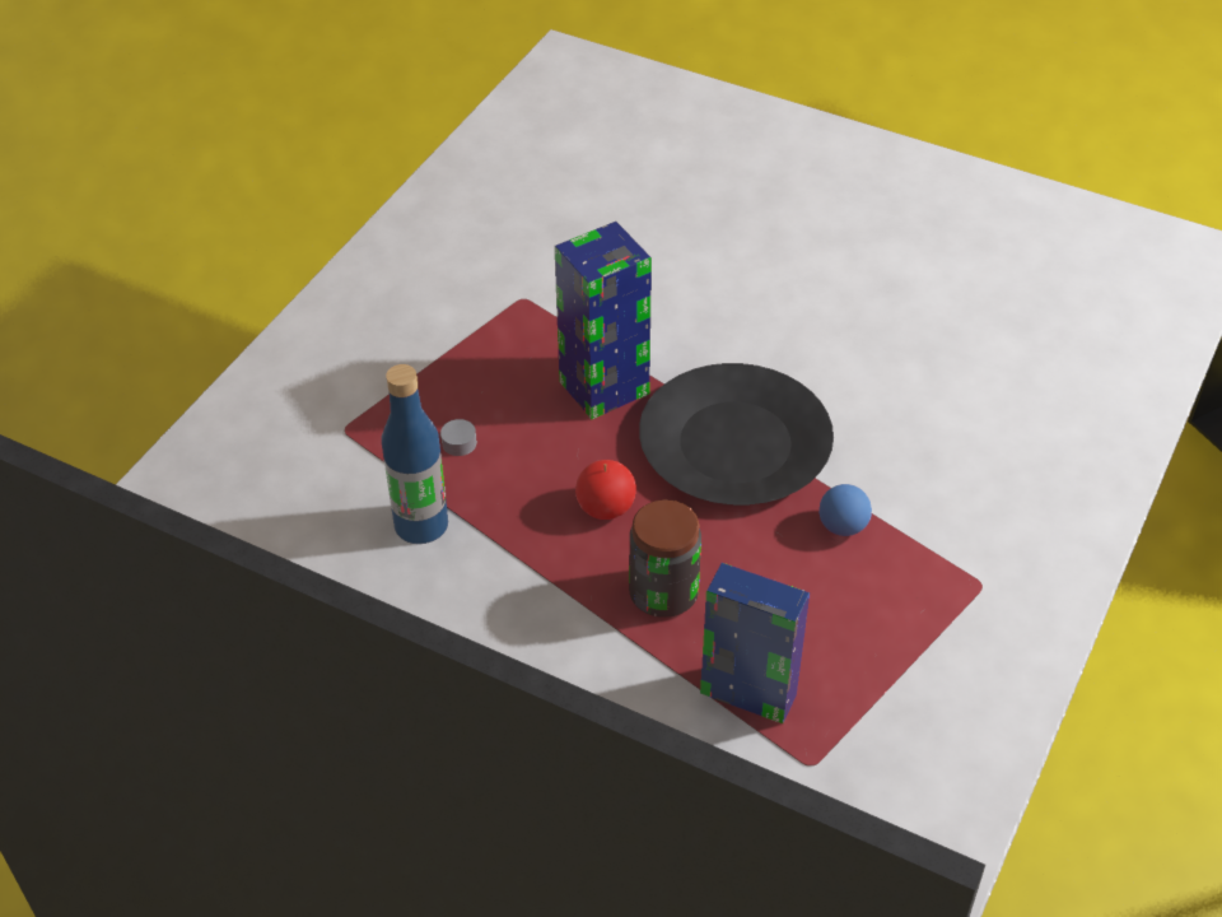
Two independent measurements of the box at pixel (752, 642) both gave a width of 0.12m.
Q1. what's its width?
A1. 0.12m

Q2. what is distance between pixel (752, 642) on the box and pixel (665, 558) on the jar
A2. roughly 0.18m

